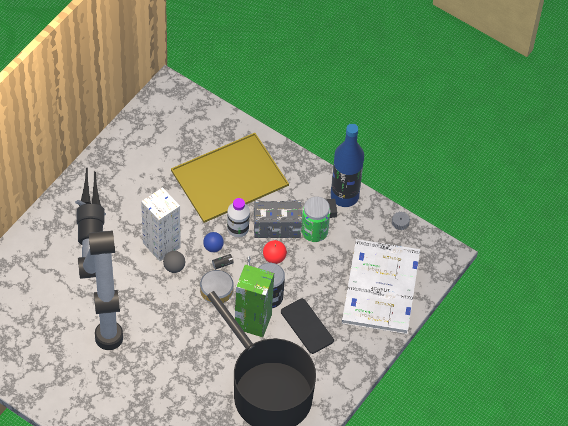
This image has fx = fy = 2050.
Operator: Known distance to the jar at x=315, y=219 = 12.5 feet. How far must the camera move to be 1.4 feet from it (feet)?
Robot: 11.1 feet.
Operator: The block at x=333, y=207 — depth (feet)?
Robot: 12.8 feet.
